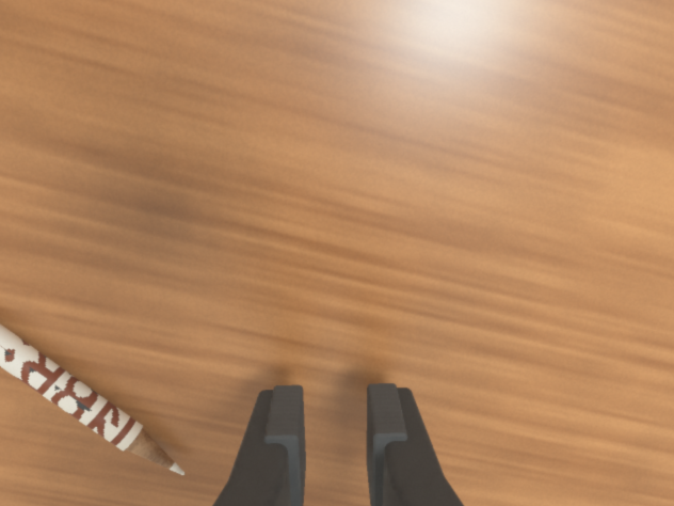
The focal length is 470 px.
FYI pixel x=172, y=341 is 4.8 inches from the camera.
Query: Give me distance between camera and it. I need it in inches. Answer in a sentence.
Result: In camera coordinates, pixel x=172, y=341 has a depth of 4.8 inches.
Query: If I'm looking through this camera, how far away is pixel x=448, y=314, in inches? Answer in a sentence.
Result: The distance between the lens and pixel x=448, y=314 is 4.8 inches.
